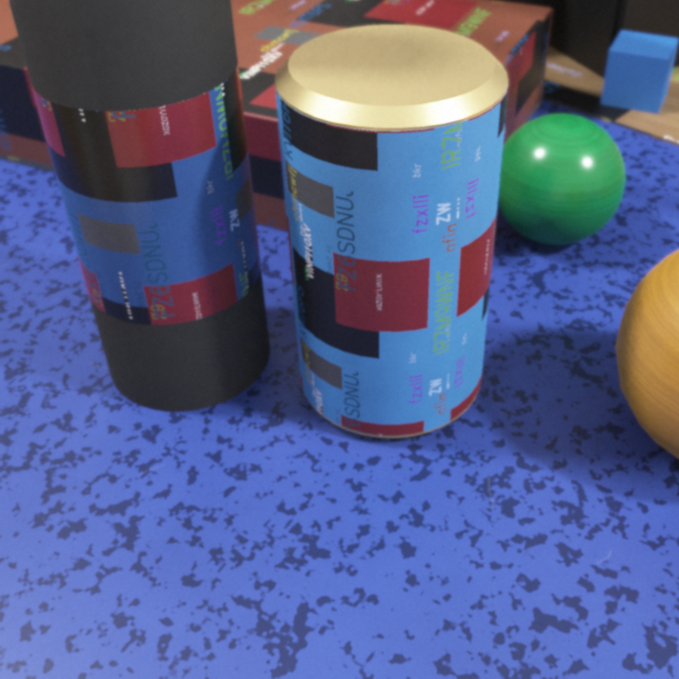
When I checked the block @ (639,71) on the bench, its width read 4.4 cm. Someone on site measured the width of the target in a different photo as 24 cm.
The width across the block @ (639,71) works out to 4.4 cm.
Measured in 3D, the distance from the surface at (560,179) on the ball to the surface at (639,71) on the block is 20.9 cm.
